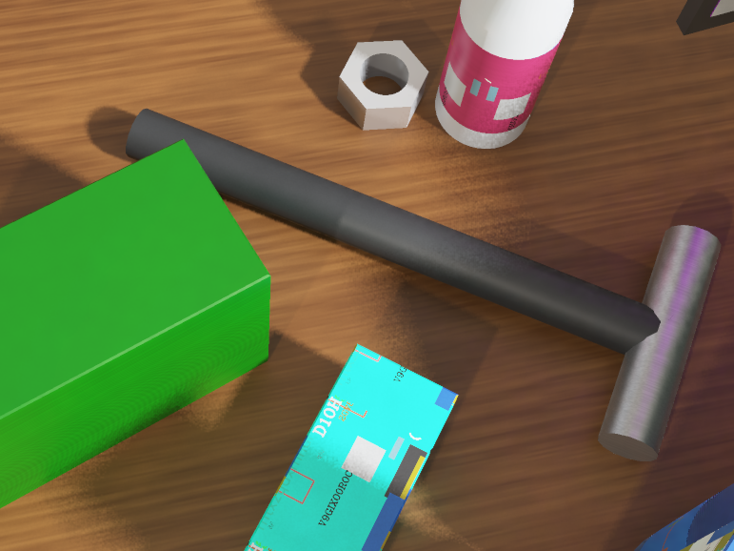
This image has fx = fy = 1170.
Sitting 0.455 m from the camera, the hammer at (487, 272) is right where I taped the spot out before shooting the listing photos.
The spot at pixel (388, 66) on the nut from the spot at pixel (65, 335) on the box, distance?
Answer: 0.204 m
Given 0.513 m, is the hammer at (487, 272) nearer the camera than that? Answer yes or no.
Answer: yes
